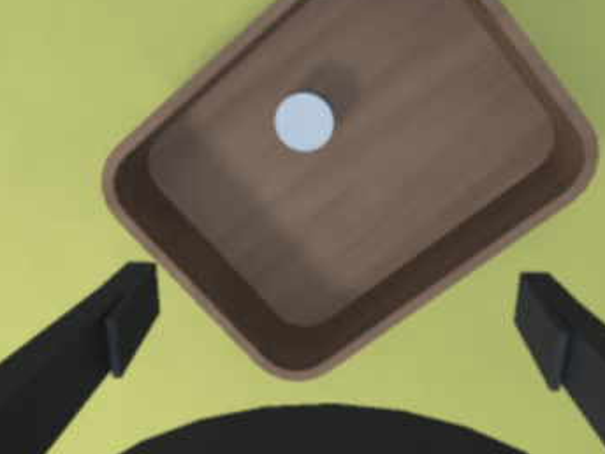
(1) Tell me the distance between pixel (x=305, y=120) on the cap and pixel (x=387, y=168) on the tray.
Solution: About 4.8 centimetres
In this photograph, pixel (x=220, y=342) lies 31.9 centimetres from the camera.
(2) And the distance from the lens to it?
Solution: 31.9 centimetres
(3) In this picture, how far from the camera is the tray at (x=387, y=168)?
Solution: About 27.2 centimetres
